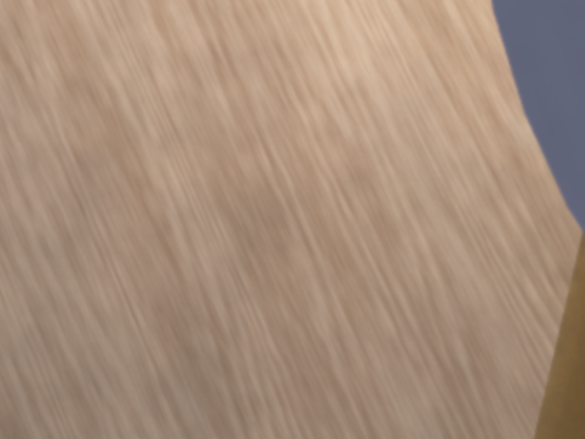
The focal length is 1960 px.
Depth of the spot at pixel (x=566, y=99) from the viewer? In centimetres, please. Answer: 30.5cm
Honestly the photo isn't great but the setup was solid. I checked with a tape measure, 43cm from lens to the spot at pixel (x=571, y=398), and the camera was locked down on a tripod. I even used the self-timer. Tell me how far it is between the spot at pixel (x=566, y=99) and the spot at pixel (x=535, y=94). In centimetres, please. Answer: 1.5cm
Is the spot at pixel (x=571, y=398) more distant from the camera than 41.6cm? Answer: yes
